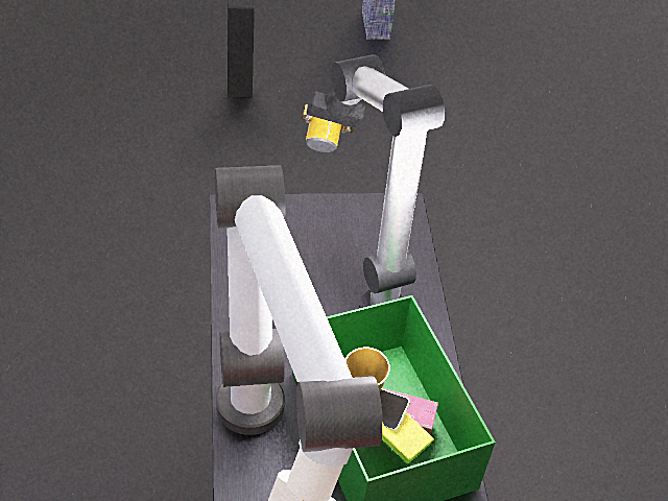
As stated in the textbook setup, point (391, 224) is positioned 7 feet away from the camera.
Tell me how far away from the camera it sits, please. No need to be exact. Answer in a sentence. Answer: The camera is separated from point (391, 224) by 7 feet.
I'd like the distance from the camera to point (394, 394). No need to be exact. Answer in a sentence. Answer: The camera is separated from point (394, 394) by 7 feet.
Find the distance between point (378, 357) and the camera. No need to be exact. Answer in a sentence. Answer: In camera coordinates, point (378, 357) has a depth of 7 feet.
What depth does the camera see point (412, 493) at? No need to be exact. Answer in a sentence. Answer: The camera sees point (412, 493) at a depth of 7 feet.
